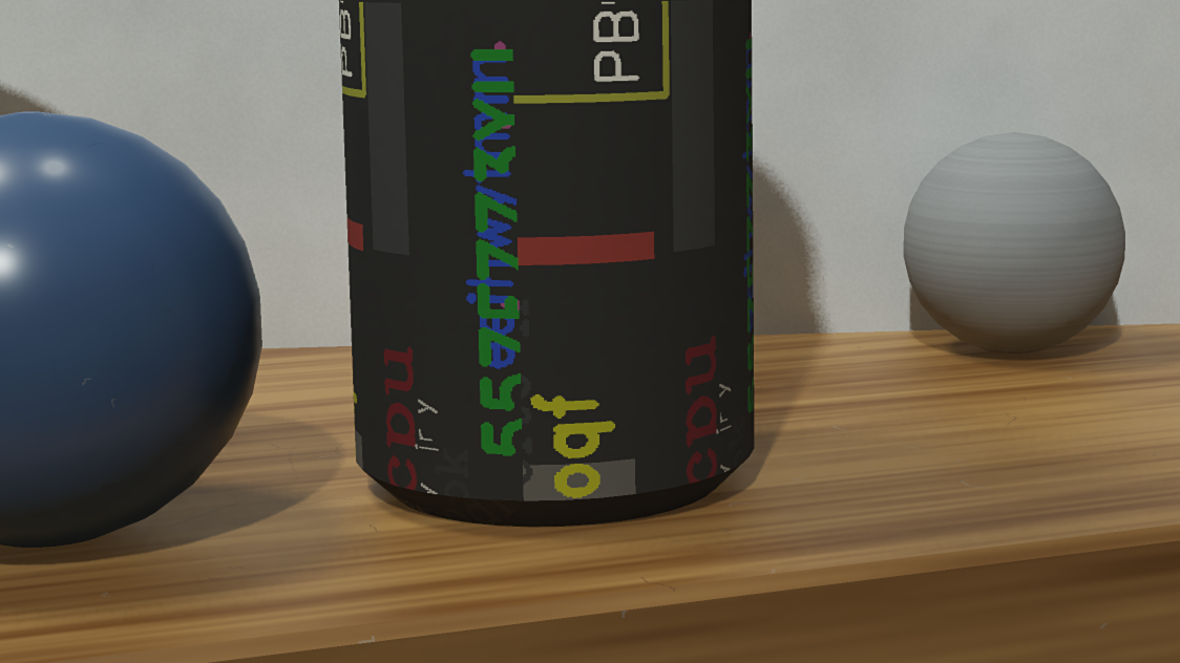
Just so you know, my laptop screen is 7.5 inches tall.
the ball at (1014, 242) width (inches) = 1.9
